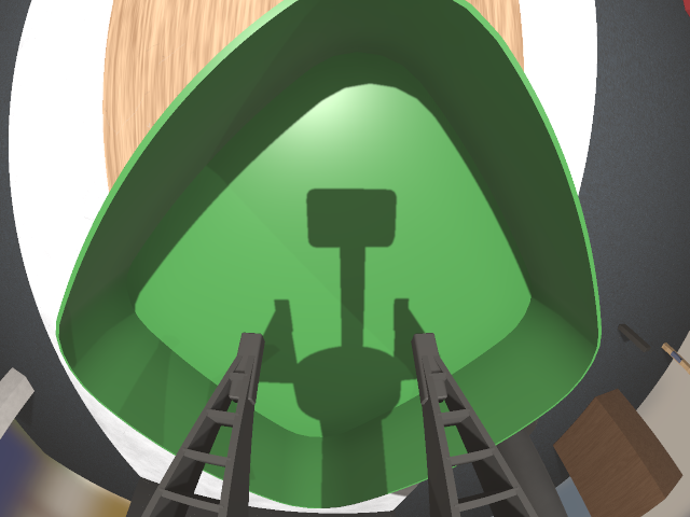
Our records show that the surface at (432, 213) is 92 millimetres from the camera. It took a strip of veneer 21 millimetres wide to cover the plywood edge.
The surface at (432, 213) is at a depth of 92 millimetres.
